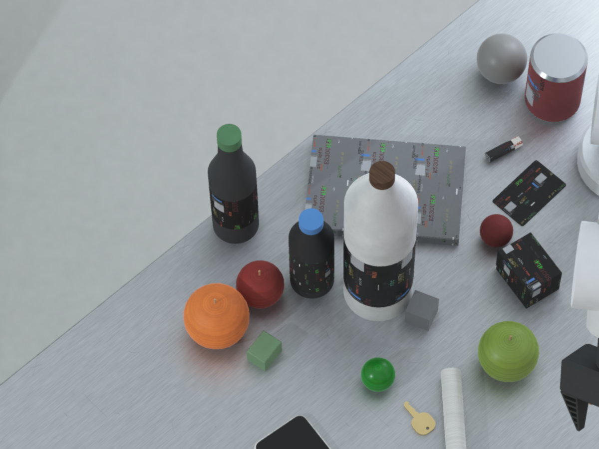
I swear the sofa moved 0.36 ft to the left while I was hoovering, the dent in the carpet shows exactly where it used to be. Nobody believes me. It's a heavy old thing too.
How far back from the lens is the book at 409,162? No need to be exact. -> About 10 ft.
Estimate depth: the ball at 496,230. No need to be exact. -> About 10 ft.
